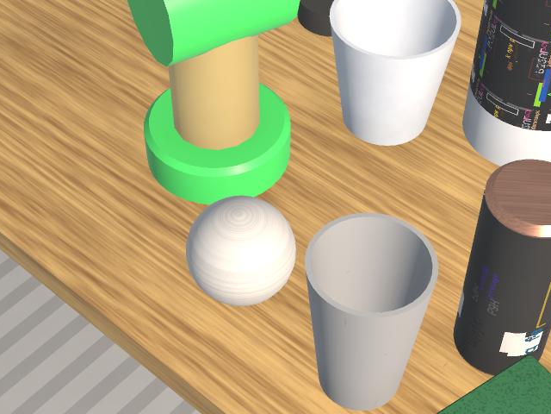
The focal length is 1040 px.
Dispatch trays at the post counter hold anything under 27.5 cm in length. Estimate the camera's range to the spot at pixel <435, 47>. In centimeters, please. About 72.7 cm
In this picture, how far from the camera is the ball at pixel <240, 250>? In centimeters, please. About 59.9 cm
